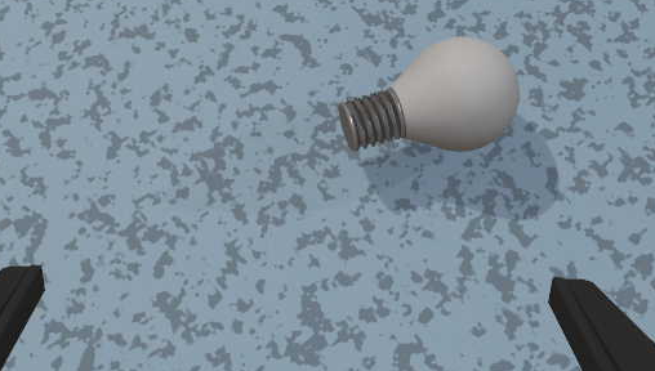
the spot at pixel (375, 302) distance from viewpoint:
6.9in
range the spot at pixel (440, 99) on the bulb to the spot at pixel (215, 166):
2.2in
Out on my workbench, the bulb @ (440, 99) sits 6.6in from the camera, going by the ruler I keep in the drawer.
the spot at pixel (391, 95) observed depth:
6.8in
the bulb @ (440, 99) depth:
6.6in
